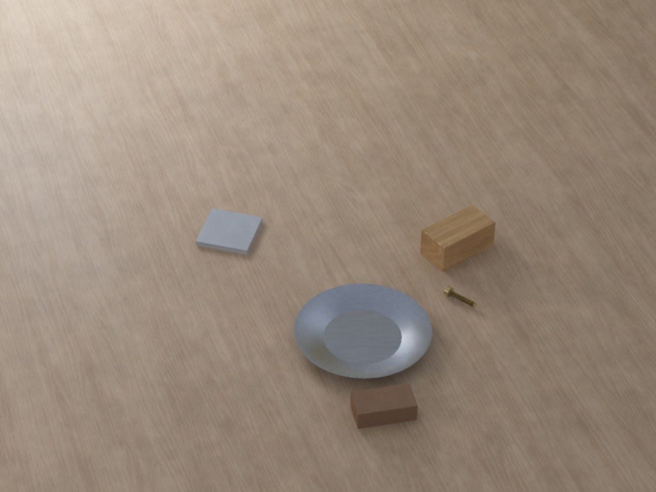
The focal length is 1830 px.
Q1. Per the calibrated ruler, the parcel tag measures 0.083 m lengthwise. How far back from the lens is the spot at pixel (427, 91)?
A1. 3.06 m

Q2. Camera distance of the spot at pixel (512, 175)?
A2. 2.89 m

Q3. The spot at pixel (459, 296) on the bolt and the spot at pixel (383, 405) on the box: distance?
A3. 0.27 m

